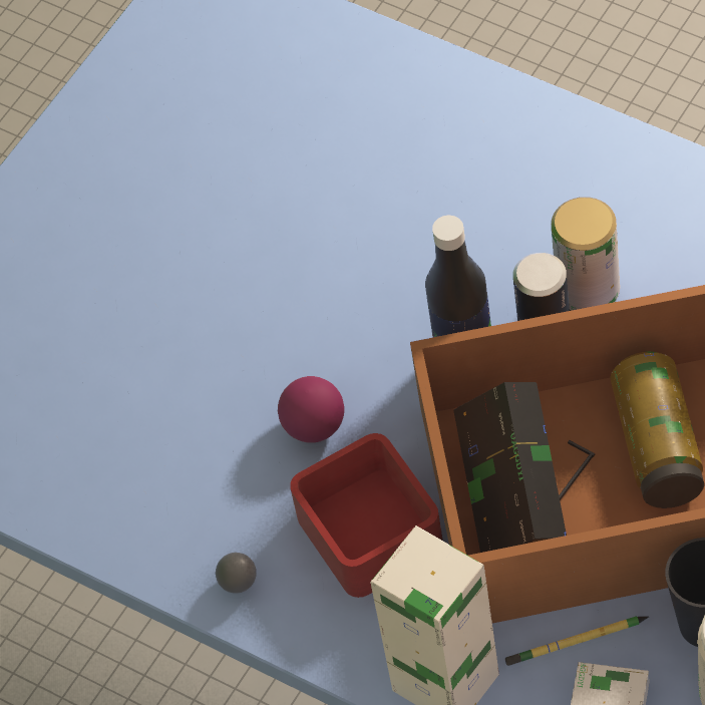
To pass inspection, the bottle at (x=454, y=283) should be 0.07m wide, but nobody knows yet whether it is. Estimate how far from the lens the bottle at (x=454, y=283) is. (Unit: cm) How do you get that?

Real size ≈ 5.4 cm
Opposite edges: (427, 278), (481, 270)
Apparent size = √((481 - 427)² + (278 - 270)²) = 55 px
Focal length ≈ 3080 px
Depth = focal length · real size / apparent size = 3080 · 5.4 / 55 = 302.4 cm
